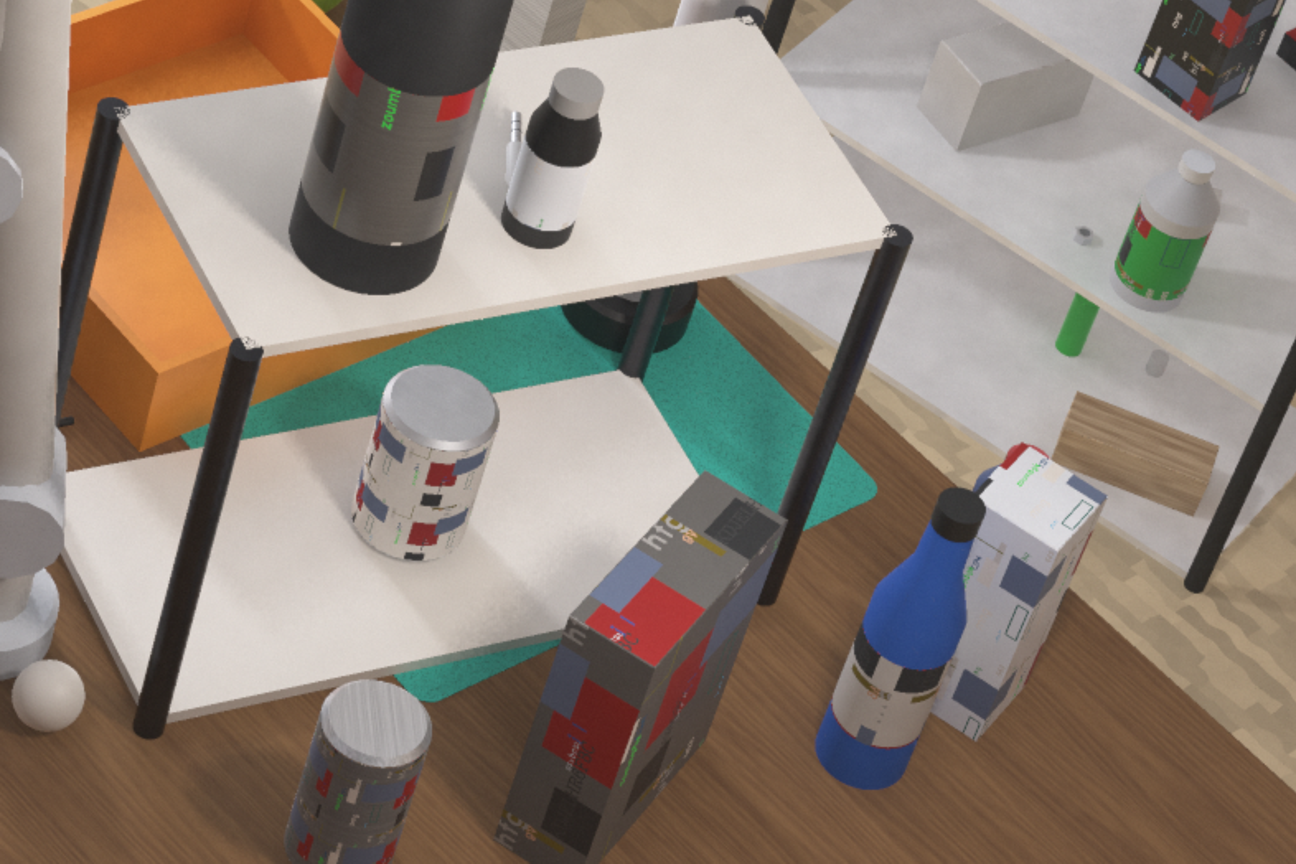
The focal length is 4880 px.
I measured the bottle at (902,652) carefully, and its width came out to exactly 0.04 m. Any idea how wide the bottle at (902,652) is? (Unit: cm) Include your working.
Real span ≈ 4.0 cm (your figure)
There's nothing to calculate: the width is 4.0 cm.
